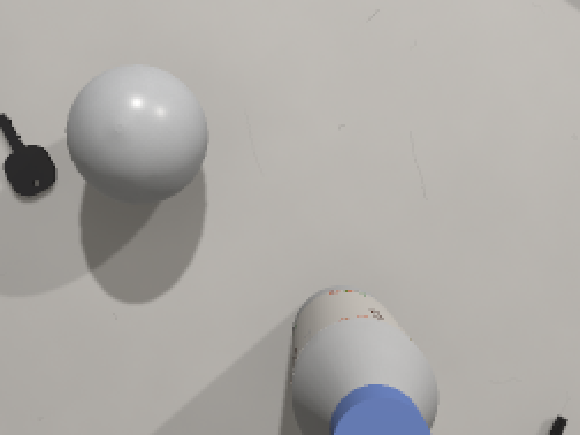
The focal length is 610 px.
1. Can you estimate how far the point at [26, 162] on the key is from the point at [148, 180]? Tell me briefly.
Just about 9.5 cm.
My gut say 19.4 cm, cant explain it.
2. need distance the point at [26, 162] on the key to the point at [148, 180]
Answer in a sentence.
I get 9.5 cm.
